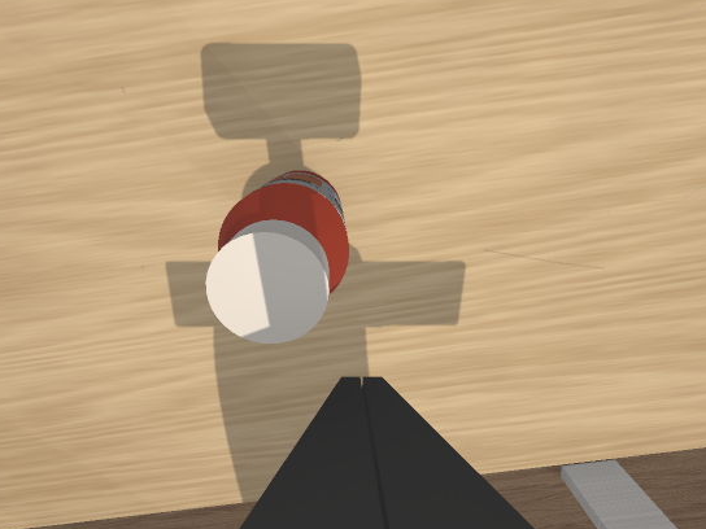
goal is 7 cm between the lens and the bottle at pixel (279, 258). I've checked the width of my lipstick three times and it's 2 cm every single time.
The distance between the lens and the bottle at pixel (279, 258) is 8 cm.
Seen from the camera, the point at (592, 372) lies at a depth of 22 cm.
